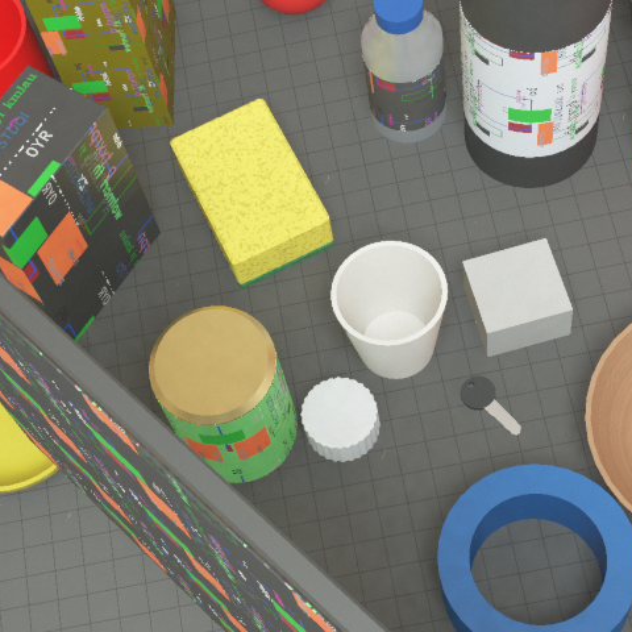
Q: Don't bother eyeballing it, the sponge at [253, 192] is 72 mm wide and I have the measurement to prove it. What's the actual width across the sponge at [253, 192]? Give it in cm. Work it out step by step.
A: Physical size = 7.2 cm, as given
So the width is 7.2 cm.
